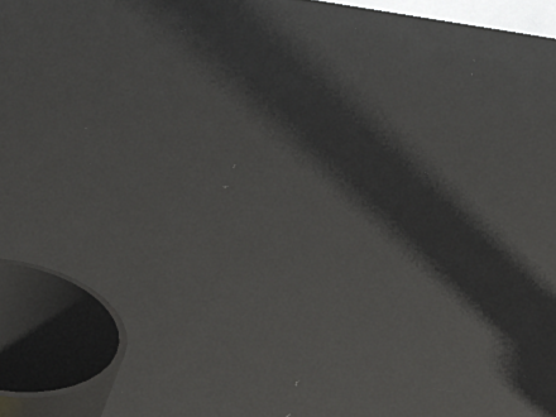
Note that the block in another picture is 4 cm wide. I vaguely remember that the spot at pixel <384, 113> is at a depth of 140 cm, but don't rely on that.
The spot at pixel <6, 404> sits 54 cm from the camera.
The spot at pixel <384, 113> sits 107 cm from the camera.
